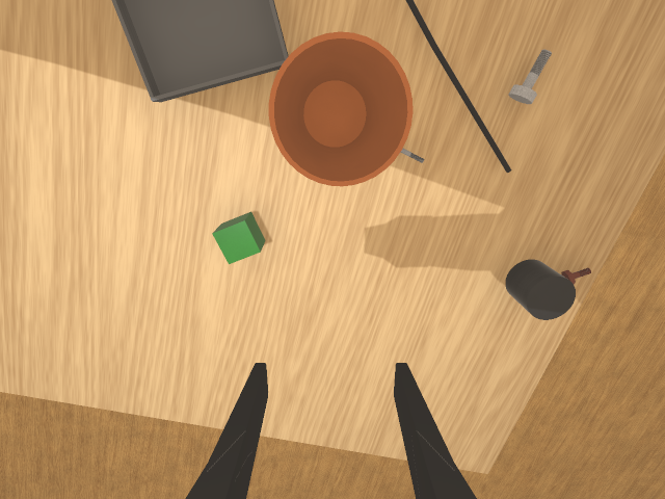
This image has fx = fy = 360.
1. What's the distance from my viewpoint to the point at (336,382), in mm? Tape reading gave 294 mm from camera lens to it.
294
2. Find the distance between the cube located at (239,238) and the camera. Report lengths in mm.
226
